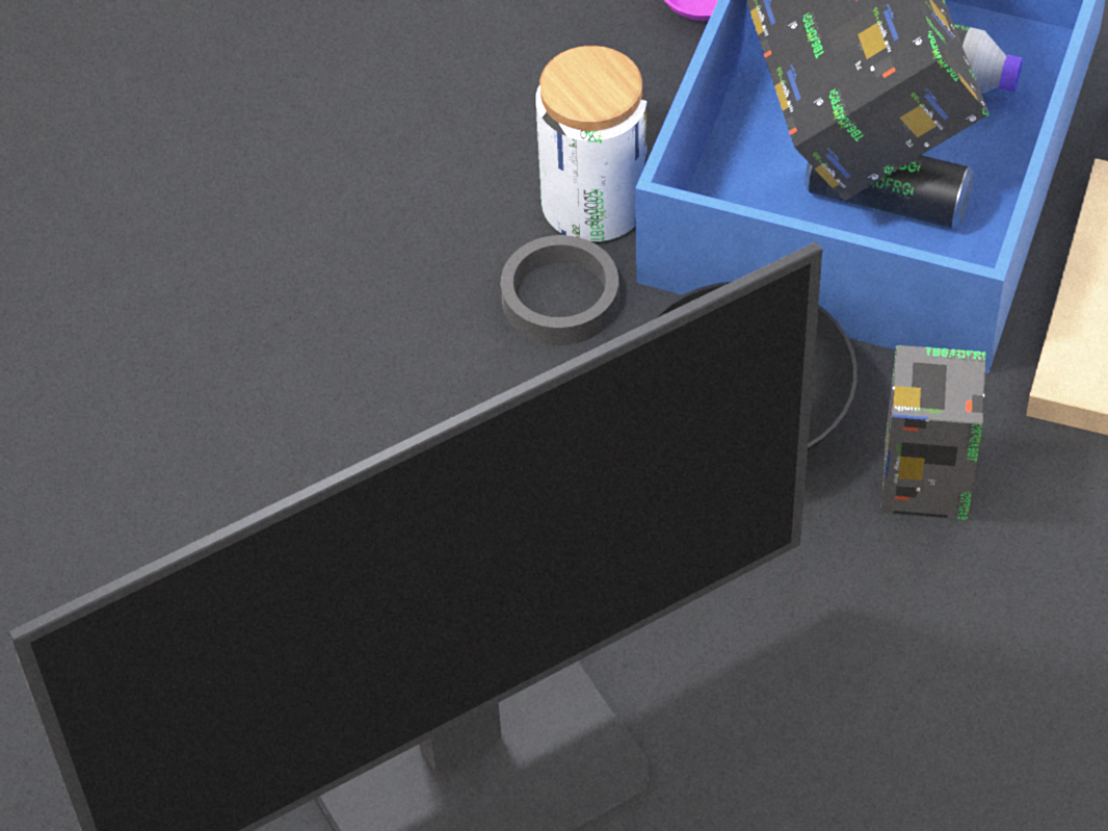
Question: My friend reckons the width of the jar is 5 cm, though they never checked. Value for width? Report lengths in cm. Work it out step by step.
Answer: Distance ≈ 223.5 cm
Edges: (538, 143), (645, 143)
Size in pixels = 645 − 538 = 107 px
Focal length ≈ 2770 px
Physical size = distance × size in pixels / focal length = 223.5 × 107 / 2770 = 8.6 cm
